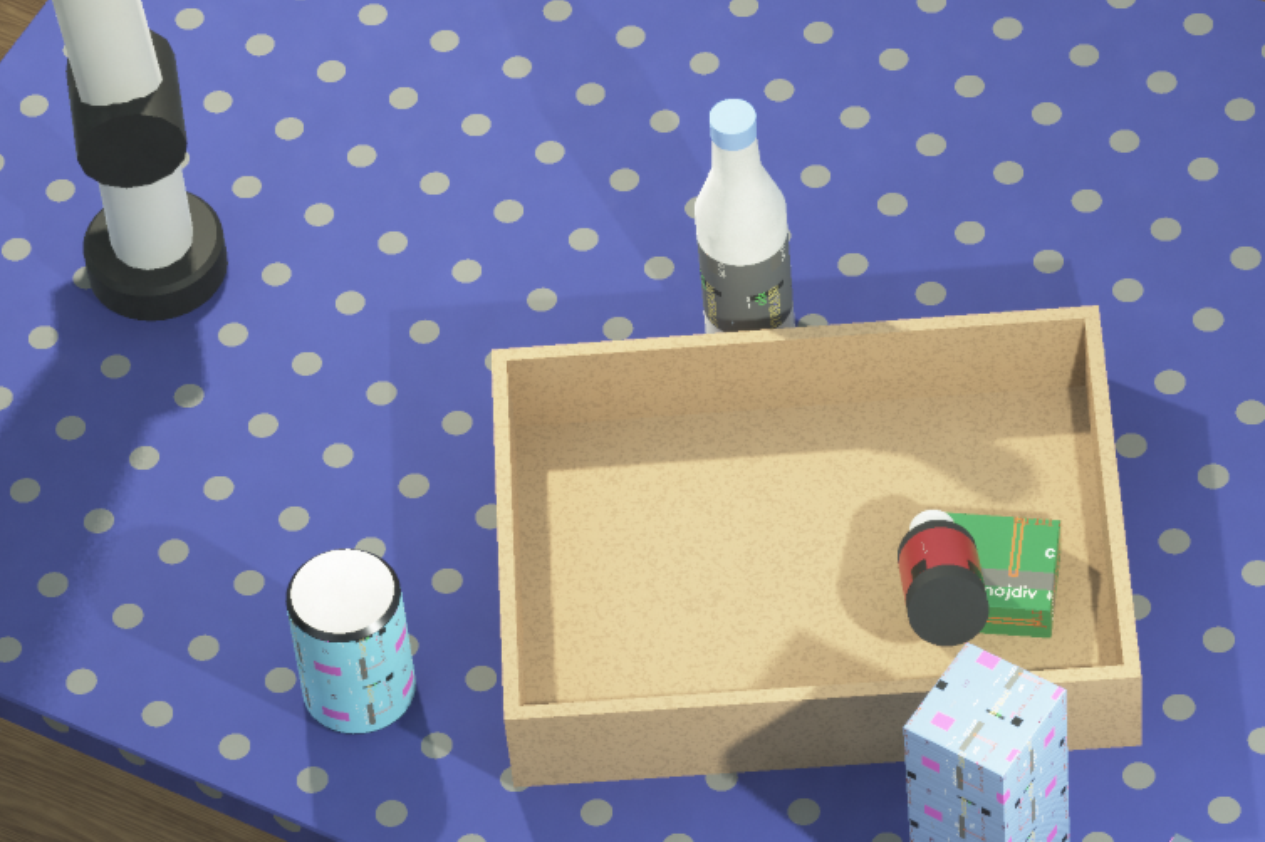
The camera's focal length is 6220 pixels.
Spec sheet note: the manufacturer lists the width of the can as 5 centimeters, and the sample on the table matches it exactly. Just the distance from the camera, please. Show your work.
Actual size ~ 5.0 cm (given)
Opposite edges: (296, 651), (406, 631)
Size in pixels = sqrt((406 - 296)**2 + (651 - 631)**2) = 112 px
Depth = focal length * actual size / size in pixels = 6220 * 5.0 / 112 = 277.7 cm
